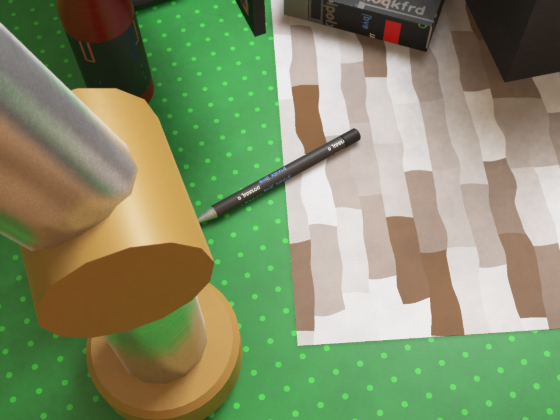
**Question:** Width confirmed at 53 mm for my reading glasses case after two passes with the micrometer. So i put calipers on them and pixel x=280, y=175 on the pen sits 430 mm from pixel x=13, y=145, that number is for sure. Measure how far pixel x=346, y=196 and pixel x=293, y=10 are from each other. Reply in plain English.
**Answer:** Measured in 3D, the distance from pixel x=346, y=196 to pixel x=293, y=10 is 240 mm.

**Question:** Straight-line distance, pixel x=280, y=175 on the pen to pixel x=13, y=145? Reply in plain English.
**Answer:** Between pixel x=280, y=175 on the pen and pixel x=13, y=145, the distance is 430 mm.

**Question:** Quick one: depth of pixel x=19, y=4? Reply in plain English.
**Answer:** In camera coordinates, pixel x=19, y=4 has a depth of 840 mm.

